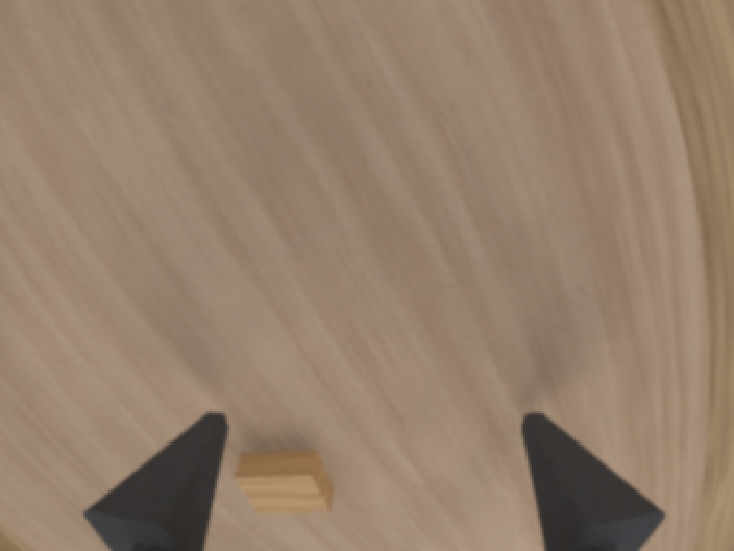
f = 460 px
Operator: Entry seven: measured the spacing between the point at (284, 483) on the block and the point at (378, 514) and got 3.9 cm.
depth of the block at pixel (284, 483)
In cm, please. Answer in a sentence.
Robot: The camera is 12 cm from the block at pixel (284, 483).
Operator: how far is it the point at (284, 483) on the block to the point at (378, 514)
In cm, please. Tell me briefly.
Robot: Straight line: 3.9 cm.
